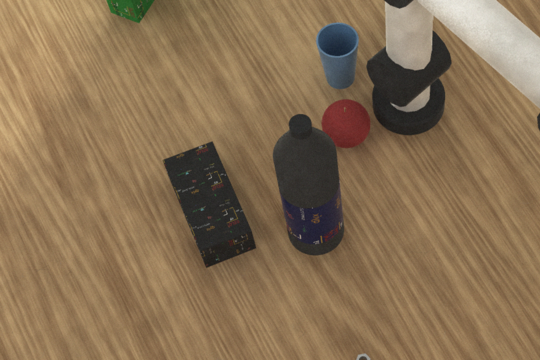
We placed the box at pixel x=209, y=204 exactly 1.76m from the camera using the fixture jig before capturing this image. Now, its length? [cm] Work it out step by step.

Distance from the camera ≈ 176.0 cm, as given
Edge pixels: (188, 150), (232, 257)
Apparent size = √((232 − 188)² + (257 − 150)²) = 116 px
Focal length ≈ 1140 px
Physical size = distance from the camera × apparent size ÷ focal length = 176.0 × 116 ÷ 1140 = 17.9 cm
